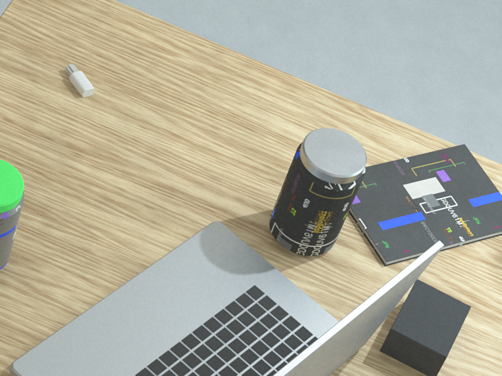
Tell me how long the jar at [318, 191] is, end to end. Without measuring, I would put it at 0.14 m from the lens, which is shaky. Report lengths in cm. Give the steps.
Distance from the camera ≈ 216.1 cm
Opposite edges: (294, 252), (342, 131)
Size in the image = sqrt((342 - 294)^2 + (252 - 131)^2) = 130 px
Focal length ≈ 1820 px
Physical size = distance from the camera * size in the image / focal length = 216.1 * 130 / 1820 = 15.4 cm
